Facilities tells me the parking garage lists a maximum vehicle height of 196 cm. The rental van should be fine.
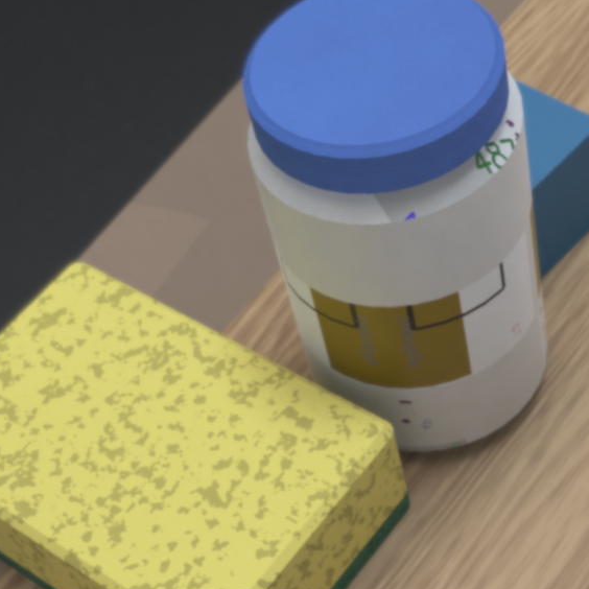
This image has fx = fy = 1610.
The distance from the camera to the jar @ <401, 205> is 35.1 cm.
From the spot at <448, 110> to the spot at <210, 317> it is 14.6 cm.
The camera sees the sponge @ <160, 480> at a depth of 39 cm.
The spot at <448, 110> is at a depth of 34.2 cm.
